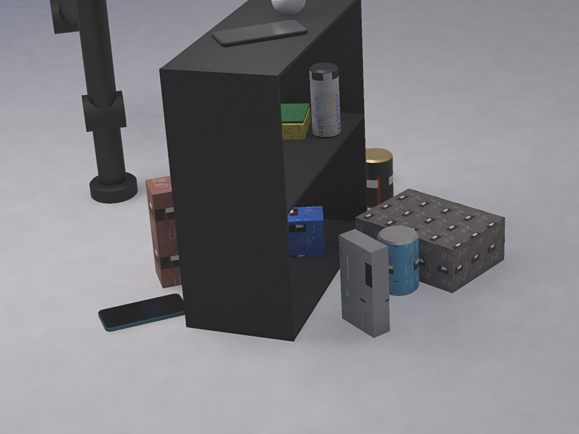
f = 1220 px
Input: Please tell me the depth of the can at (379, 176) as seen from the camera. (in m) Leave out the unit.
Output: 2.53
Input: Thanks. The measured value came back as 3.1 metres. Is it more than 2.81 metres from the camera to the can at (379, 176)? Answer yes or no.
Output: yes
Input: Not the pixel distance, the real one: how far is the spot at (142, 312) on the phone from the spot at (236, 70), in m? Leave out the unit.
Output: 0.64
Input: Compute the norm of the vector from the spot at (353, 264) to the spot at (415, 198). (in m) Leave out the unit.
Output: 0.44
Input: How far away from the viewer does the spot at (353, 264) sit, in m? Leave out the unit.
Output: 2.55
